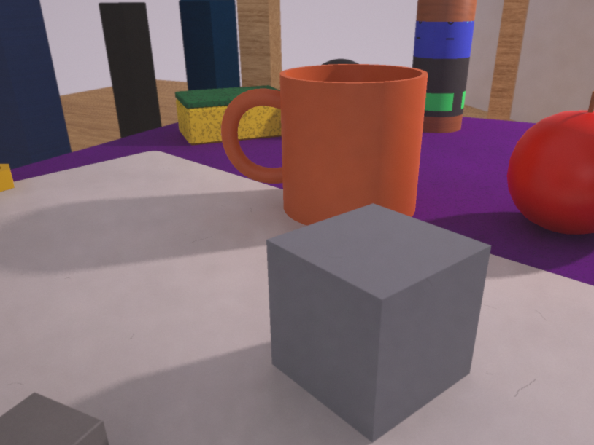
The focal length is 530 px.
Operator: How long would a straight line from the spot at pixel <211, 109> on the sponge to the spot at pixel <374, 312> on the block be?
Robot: Approximately 0.371 meters.
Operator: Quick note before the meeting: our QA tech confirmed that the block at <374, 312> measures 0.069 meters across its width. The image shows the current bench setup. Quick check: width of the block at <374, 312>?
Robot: The stated value is 0.069 meters.
